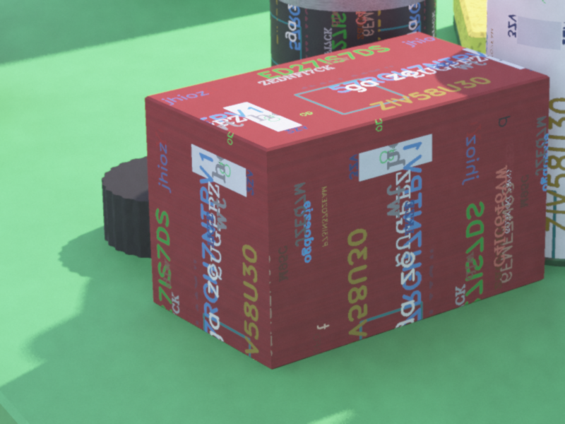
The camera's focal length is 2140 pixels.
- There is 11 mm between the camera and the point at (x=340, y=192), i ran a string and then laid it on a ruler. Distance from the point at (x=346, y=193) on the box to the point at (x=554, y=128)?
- 101 mm.
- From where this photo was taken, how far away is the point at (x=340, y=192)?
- That 11 mm doesn't fit this picture. I'd estimate 718 mm.
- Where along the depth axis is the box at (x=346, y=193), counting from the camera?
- 719 mm.
